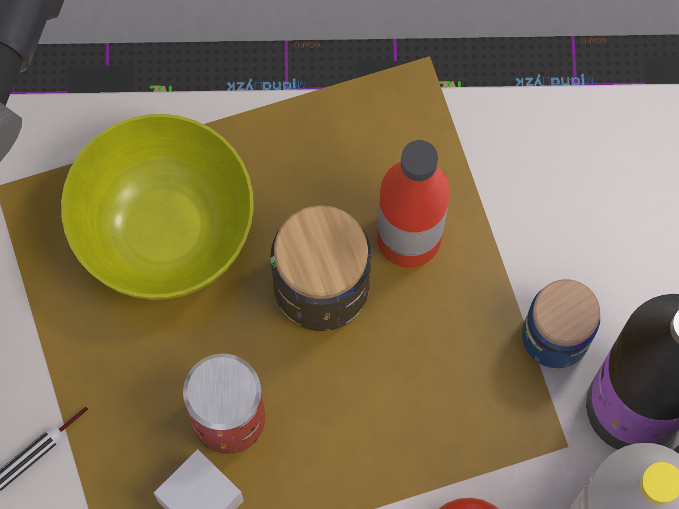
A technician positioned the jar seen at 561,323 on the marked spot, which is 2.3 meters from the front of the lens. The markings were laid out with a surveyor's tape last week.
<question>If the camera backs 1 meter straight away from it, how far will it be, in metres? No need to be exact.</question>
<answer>3.3</answer>
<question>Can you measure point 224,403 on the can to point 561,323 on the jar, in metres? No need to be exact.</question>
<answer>0.4</answer>
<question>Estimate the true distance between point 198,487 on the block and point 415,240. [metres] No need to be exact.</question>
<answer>0.4</answer>
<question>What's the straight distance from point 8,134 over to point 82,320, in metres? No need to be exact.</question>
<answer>0.3</answer>
